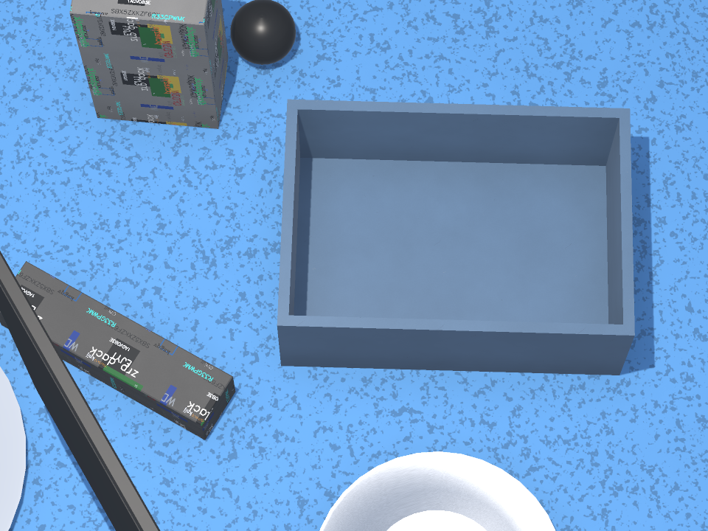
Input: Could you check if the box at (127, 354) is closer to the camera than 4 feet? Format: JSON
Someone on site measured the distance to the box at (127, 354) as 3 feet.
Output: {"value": true}
